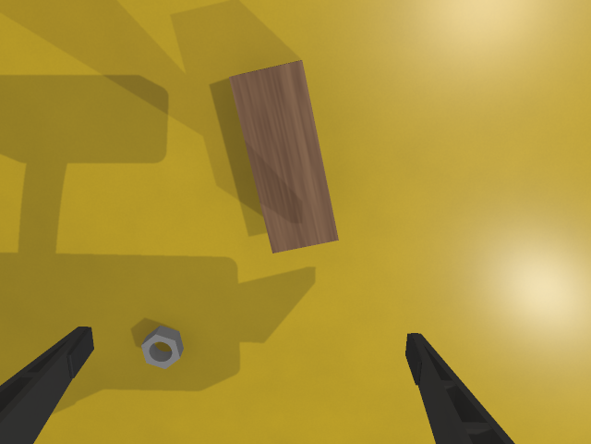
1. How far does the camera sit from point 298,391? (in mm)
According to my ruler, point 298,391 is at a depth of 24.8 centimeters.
248 mm
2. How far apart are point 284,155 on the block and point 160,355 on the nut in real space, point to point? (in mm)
121 mm
